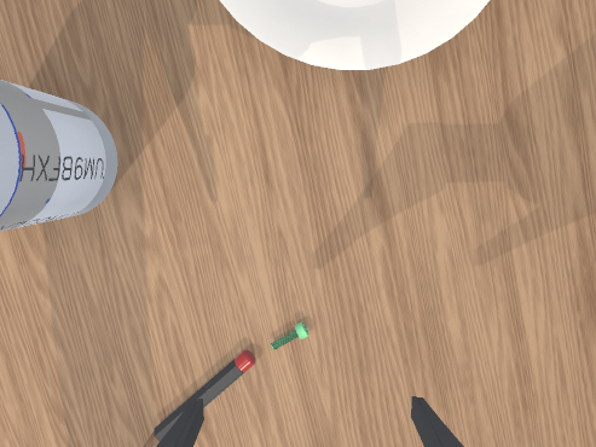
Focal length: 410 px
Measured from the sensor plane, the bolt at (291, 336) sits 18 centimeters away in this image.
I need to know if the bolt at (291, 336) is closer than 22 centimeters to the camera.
Yes
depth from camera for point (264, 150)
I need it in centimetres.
Around 17.5 centimeters
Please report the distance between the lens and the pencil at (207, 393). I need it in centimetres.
Around 18.1 centimeters
